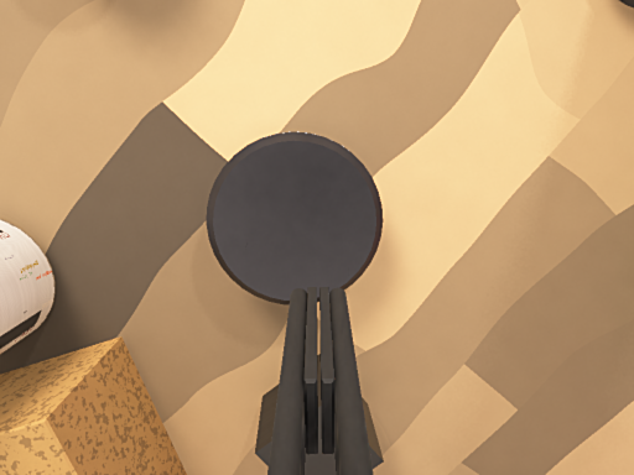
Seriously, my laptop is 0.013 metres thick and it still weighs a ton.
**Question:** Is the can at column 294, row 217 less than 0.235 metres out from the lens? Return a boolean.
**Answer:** true

